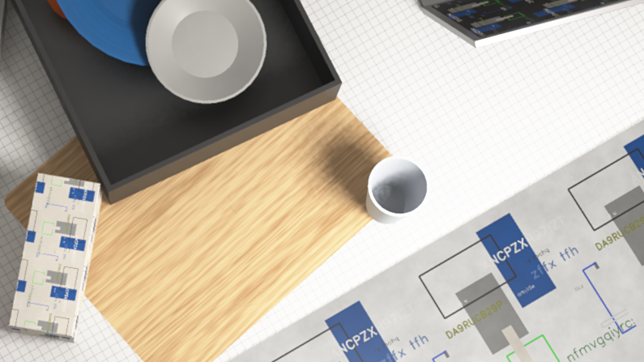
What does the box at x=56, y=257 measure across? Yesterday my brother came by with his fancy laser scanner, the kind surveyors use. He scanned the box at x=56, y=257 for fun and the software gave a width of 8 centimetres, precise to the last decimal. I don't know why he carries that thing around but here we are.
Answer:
8 centimetres.
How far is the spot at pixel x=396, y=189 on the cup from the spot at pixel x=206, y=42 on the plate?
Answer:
About 30 centimetres.
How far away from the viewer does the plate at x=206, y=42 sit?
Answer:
About 197 centimetres.
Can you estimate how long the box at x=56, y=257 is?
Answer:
About 19 centimetres.
